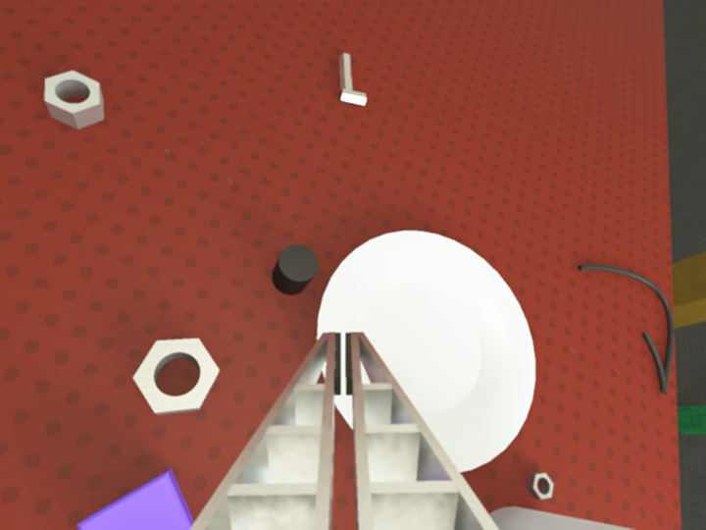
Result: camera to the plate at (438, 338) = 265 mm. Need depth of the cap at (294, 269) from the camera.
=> 229 mm
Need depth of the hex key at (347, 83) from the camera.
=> 314 mm
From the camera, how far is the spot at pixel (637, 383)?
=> 310 mm
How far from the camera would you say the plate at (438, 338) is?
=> 265 mm
